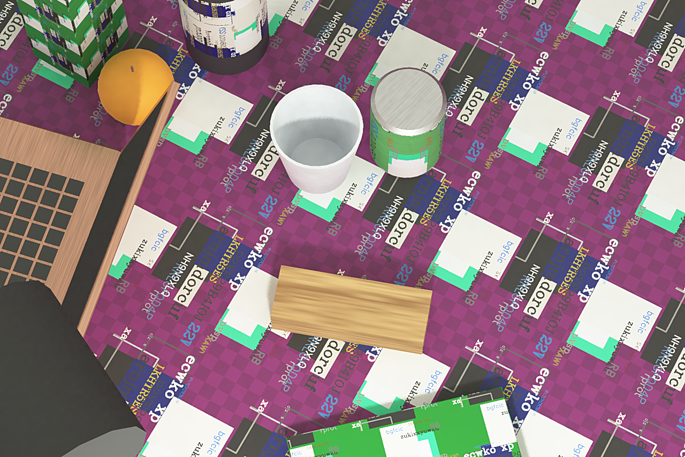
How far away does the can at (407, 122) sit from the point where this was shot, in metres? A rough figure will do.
Around 1.9 metres.
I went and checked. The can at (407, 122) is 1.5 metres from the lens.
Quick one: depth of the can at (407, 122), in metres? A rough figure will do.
1.5 metres.
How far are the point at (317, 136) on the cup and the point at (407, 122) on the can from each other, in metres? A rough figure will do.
Straight line: 0.1 metres.
